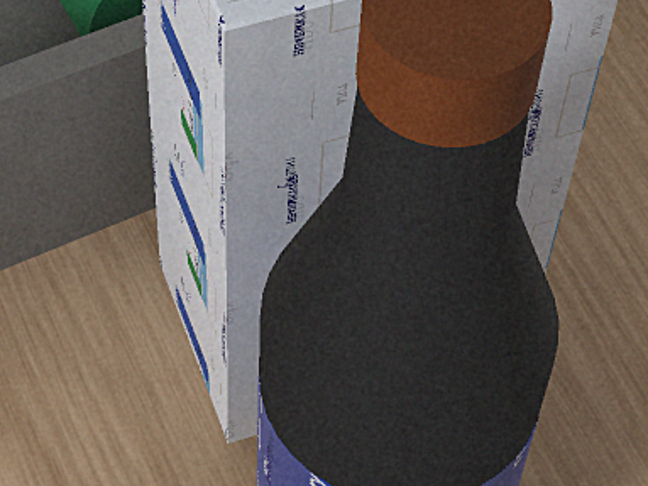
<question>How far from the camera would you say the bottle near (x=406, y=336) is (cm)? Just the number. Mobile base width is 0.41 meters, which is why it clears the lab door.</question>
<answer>32.4</answer>
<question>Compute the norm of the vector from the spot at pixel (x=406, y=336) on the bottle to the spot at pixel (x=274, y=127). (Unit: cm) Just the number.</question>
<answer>7.6</answer>
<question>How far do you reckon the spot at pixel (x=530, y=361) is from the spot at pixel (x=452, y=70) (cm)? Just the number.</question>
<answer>8.7</answer>
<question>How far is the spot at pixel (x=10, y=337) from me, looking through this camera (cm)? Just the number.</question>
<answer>51.1</answer>
